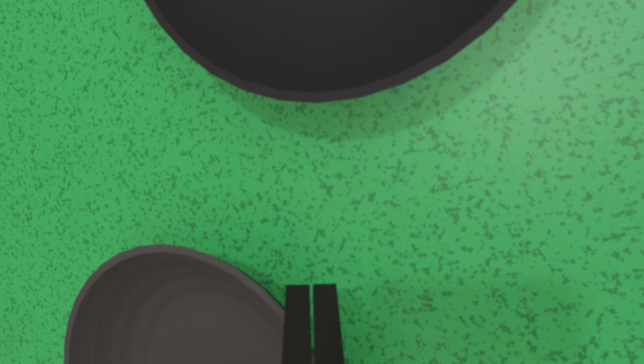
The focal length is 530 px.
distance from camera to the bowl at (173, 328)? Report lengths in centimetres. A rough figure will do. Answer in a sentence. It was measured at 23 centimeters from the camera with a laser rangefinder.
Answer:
The scene depth at the bowl at (173, 328) is 23 centimeters.
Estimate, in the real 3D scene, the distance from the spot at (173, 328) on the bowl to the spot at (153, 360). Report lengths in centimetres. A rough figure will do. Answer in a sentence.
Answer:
The vector from the spot at (173, 328) on the bowl to the spot at (153, 360) has a length of 2 centimeters.
